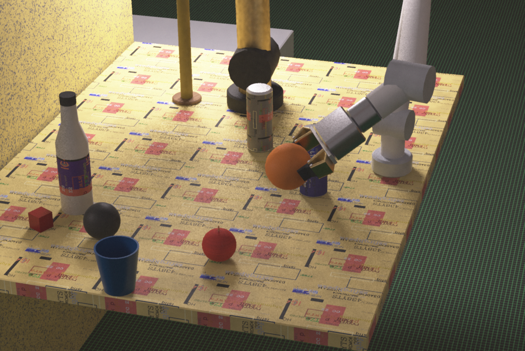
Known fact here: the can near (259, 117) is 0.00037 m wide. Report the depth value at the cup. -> 1.98 m
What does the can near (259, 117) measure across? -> Roughly 0.05 m. The 0.00037 m figure must have the wrong number or unit.
